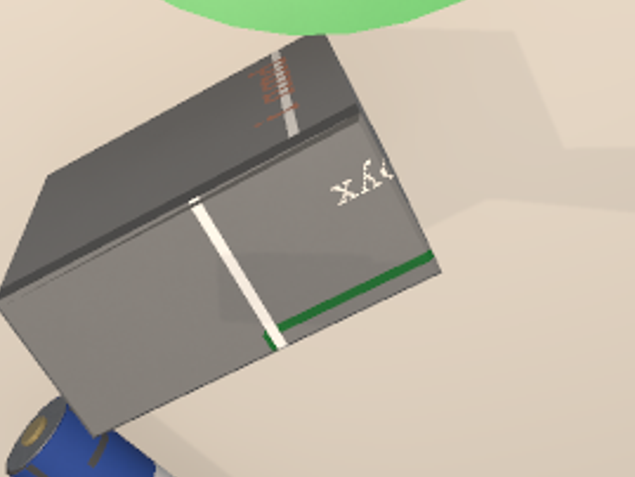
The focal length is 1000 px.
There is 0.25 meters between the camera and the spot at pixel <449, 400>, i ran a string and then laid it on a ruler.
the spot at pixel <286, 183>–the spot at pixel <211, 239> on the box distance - 0.015 meters
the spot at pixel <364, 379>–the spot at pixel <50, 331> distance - 0.101 meters
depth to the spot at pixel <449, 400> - 0.25 meters
